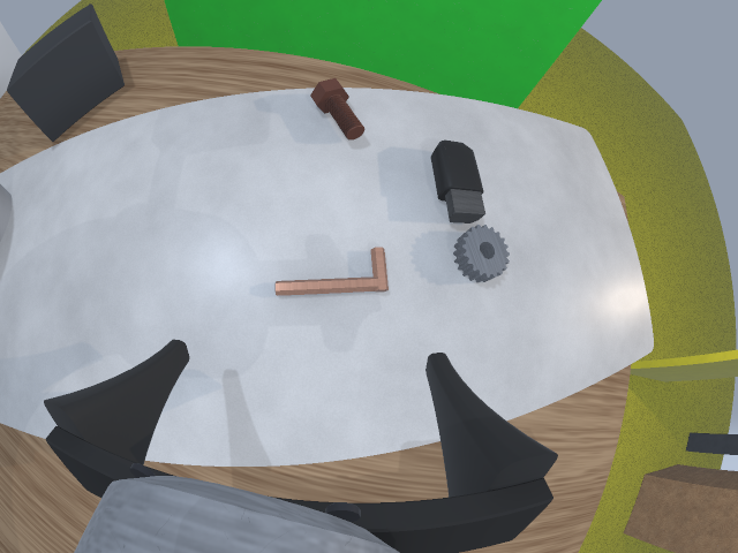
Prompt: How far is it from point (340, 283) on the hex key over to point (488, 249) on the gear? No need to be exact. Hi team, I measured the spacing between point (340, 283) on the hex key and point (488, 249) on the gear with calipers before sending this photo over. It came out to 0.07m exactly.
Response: 0.07m

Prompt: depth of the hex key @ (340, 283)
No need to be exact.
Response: 0.12m

